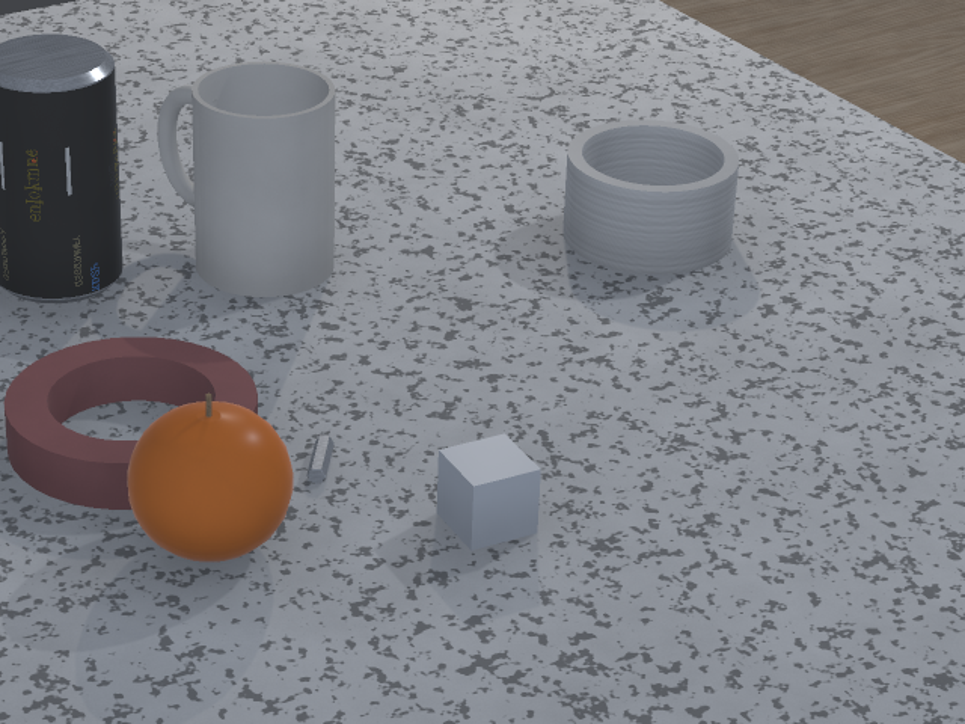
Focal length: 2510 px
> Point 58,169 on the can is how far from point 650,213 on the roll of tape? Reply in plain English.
Just about 304 mm.
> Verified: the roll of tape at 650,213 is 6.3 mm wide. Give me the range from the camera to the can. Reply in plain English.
Around 1228 mm.
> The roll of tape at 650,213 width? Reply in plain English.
I think there's been a mix-up: it looks like 89 mm, not 6.3 mm.
